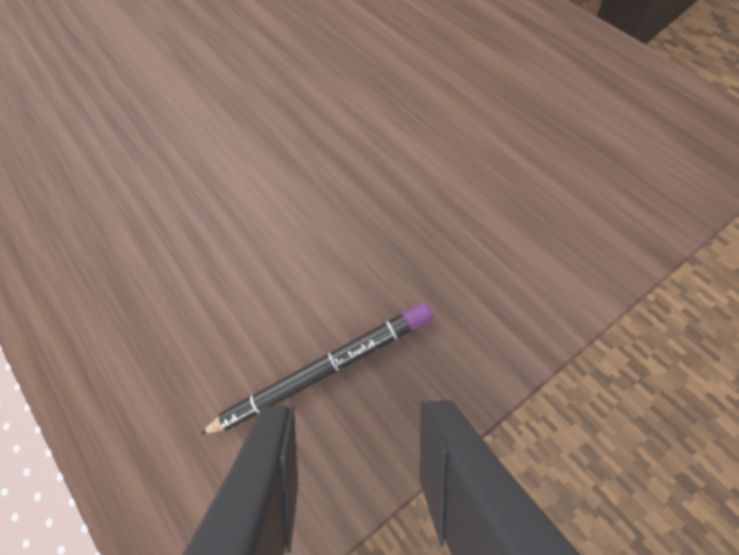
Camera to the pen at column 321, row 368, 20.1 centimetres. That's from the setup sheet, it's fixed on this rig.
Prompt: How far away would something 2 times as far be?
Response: 40.2 centimetres

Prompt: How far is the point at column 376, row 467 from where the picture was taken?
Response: approx. 19.2 centimetres

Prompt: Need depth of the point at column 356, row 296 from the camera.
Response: approx. 22.1 centimetres

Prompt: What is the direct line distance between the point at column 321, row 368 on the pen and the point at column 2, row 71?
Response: approx. 37.6 centimetres

